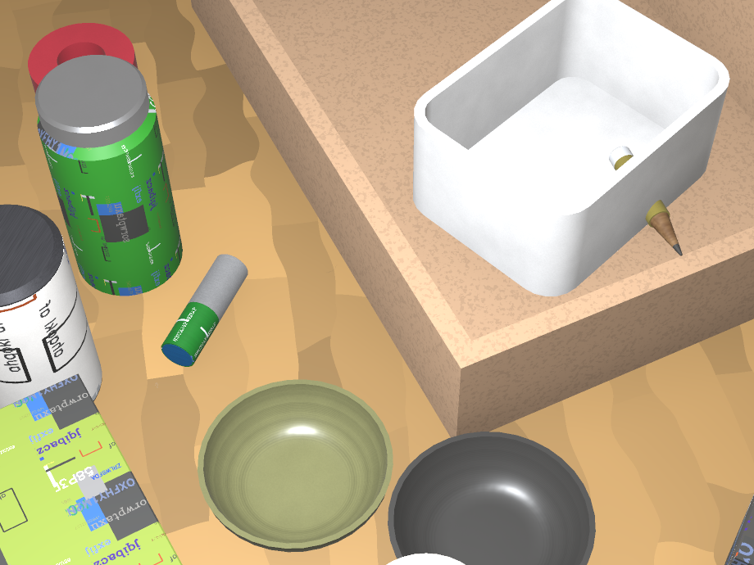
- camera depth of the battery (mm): 791
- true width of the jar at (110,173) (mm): 61
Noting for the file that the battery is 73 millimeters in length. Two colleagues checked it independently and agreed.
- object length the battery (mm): 73
